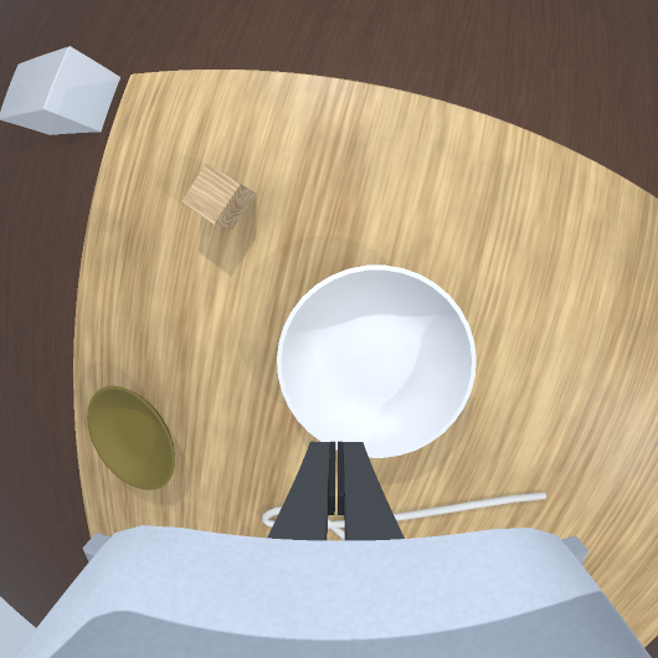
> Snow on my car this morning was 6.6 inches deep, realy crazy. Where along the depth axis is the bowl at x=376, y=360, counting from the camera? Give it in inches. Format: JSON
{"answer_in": 9.5}
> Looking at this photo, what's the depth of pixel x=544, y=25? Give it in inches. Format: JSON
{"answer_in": 27.3}
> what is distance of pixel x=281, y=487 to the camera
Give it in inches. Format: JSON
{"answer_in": 10.8}
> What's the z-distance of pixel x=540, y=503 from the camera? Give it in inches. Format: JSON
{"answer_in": 9.7}
